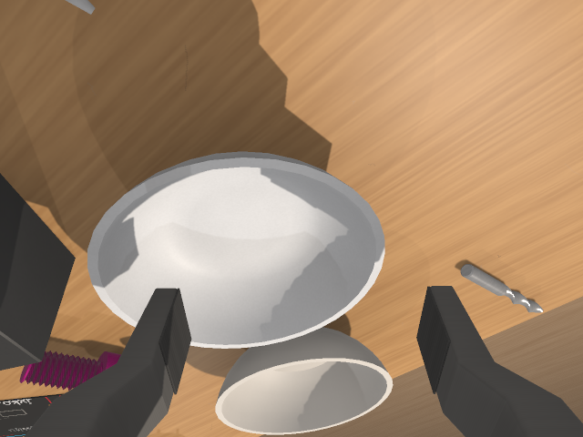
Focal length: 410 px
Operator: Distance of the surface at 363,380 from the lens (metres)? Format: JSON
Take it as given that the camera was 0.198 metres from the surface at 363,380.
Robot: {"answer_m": 0.198}
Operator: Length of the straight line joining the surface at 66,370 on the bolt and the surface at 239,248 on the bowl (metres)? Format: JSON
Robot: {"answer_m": 0.091}
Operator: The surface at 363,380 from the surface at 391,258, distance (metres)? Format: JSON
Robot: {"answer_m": 0.074}
